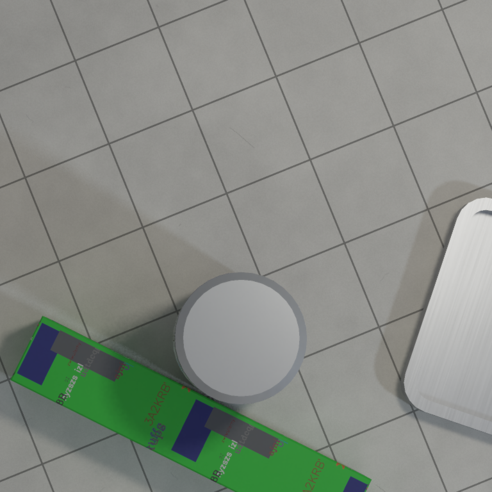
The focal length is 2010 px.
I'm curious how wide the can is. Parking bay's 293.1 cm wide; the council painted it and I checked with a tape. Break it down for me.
Distance ~ 100.2 cm
Opposite edges: (187, 299), (294, 376)
Apparent span = sqrt((294 - 187)**2 + (376 - 299)**2) = 132 px
True span = distance * apparent span / focal length = 100.2 * 132 / 2010 = 6.6 cm
